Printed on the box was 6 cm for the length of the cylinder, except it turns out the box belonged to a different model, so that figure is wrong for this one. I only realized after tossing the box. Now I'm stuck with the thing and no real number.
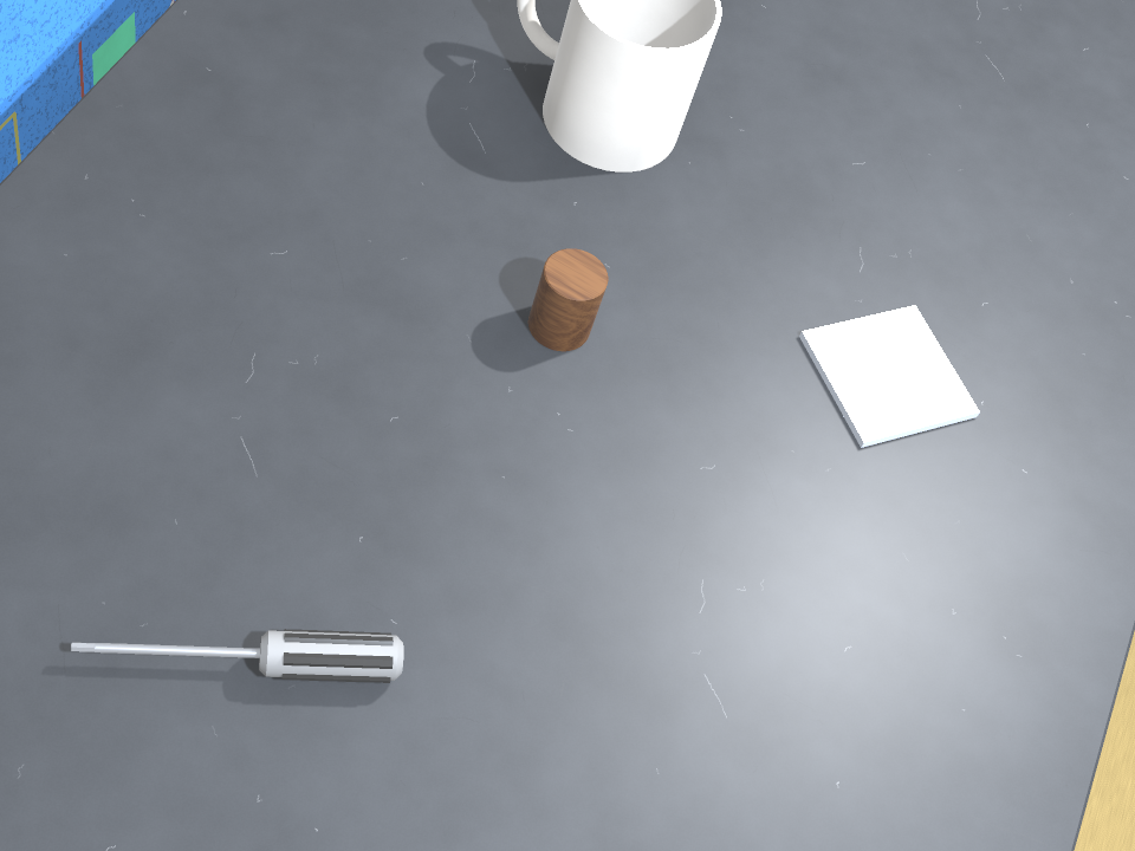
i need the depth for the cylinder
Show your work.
True span ~ 5.4 cm
Edge pixels: (551, 349), (583, 251)
Span in pixels = sqrt((583 - 551)**2 + (349 - 251)**2) = 103 px
Focal length ~ 1670 px
Depth = focal length * true span / span in pixels = 1670 * 5.4 / 103 = 87.6 cm
